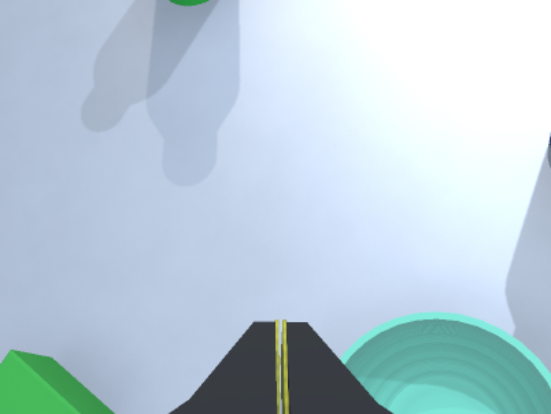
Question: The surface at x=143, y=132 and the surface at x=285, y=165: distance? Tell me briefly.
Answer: Close to 9.5 centimetres.

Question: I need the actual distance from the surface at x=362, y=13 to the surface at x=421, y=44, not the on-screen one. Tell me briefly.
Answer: Somewhere around 4.1 centimetres.

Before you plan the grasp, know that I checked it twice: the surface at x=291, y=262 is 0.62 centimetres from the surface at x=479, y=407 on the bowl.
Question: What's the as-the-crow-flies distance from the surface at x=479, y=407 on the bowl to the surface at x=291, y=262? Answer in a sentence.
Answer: Roughly 11.3 centimetres. The 0.62 centimetres figure must have the wrong number or unit.

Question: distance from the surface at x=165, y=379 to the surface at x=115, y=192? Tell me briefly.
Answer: approx 11.5 centimetres

